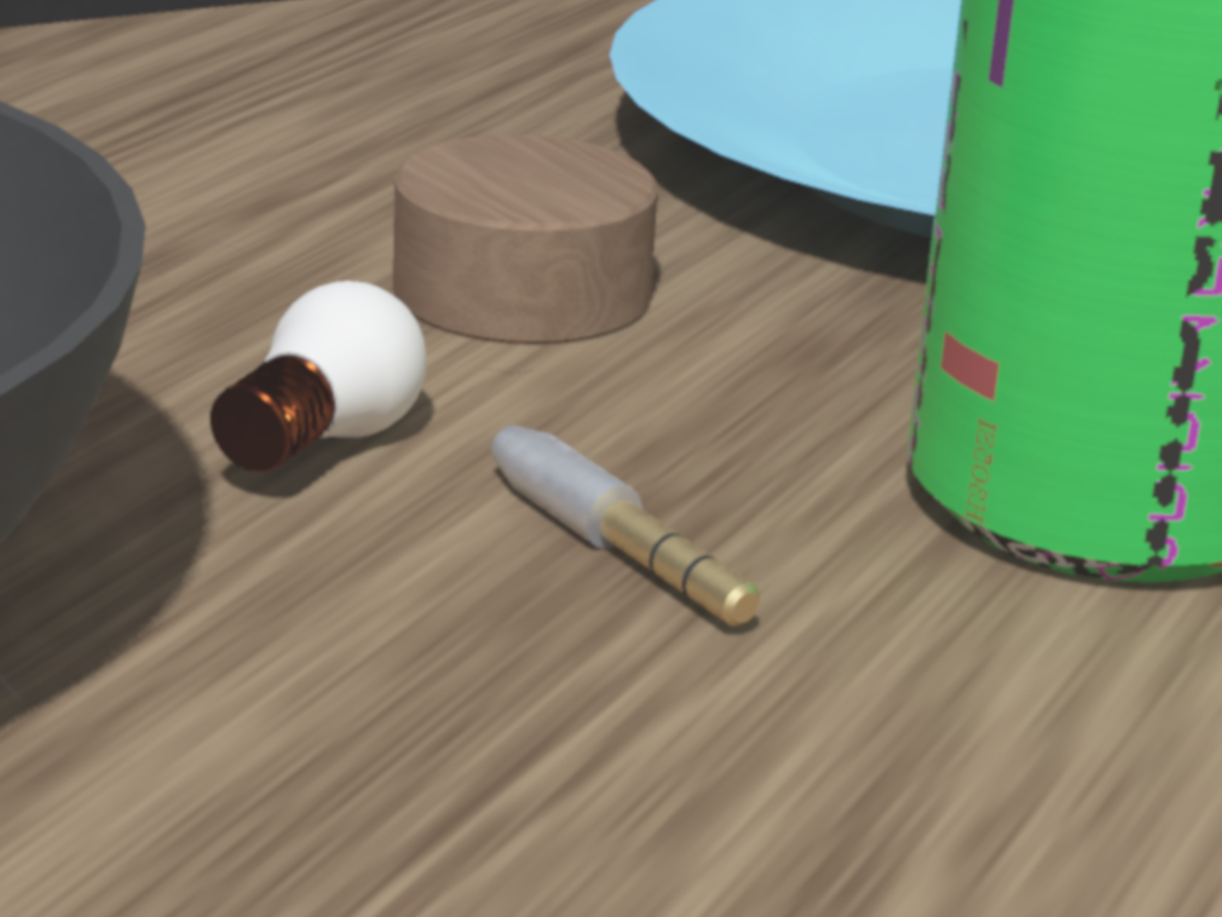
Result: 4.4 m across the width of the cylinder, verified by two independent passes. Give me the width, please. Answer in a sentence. I think there's been a mix-up: it looks like 4.4 cm, not 4.4 m.
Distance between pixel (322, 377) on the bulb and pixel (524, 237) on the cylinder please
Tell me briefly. About 5.9 cm, straight-line.
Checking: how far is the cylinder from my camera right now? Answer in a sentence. The camera is 43 cm from the cylinder.
